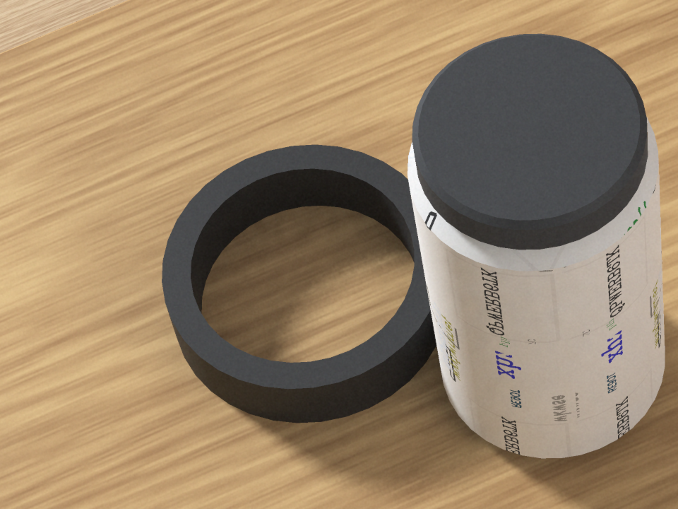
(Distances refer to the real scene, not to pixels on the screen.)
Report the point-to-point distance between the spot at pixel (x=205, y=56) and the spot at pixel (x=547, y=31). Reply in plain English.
From the spot at pixel (x=205, y=56) to the spot at pixel (x=547, y=31) it is 12.5 cm.

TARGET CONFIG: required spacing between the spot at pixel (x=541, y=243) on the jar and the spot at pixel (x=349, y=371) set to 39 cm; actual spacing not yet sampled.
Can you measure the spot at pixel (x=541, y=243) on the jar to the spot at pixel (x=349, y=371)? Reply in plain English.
The direct distance between the spot at pixel (x=541, y=243) on the jar and the spot at pixel (x=349, y=371) works out to 13.3 cm.

